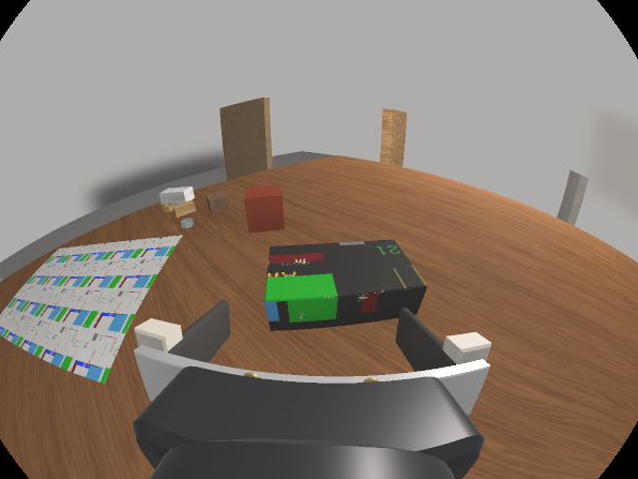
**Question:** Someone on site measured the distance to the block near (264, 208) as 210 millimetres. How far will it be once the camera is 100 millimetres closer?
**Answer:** 110 millimetres

